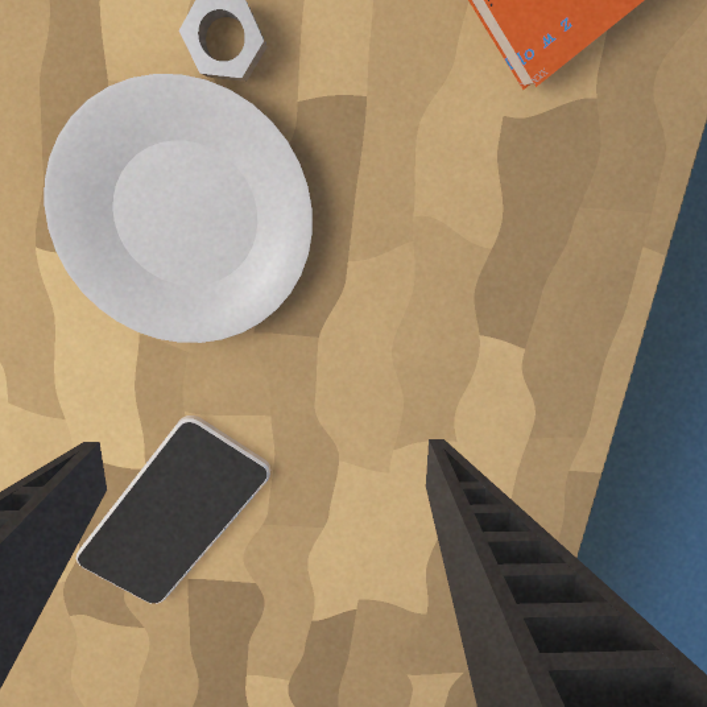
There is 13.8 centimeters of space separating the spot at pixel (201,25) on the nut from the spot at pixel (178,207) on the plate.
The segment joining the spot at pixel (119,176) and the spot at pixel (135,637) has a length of 50.6 centimeters.
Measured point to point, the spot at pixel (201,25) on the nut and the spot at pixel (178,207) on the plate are 13.8 centimeters apart.
